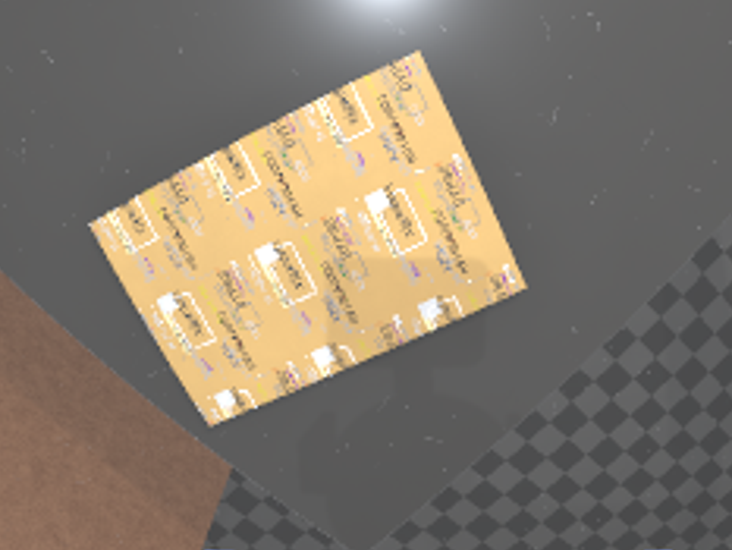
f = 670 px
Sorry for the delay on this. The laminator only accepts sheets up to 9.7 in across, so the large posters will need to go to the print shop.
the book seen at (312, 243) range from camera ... 14.8 in.
